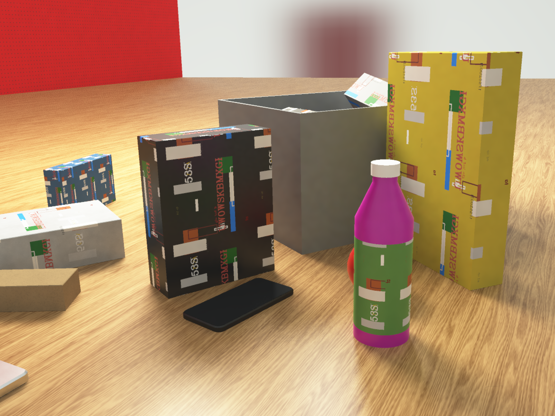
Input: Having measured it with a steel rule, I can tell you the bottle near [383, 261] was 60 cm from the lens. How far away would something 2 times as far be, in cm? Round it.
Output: 120 cm
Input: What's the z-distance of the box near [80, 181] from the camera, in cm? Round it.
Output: 114 cm
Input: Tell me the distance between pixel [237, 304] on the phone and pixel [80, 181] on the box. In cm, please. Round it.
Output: 57 cm
